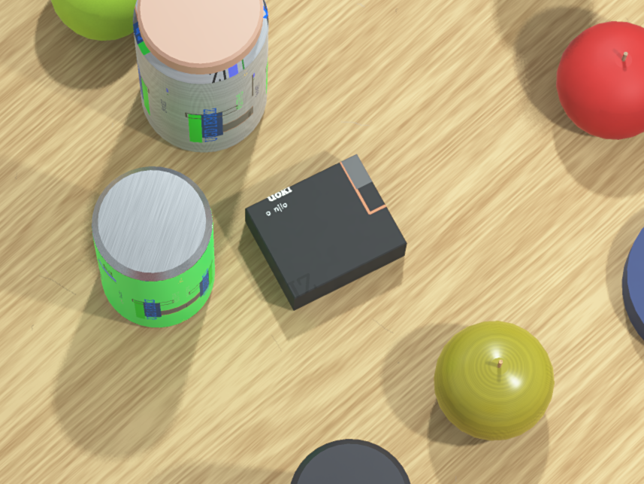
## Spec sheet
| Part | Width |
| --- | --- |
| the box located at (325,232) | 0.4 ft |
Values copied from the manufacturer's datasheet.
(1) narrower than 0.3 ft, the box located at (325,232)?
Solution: No.
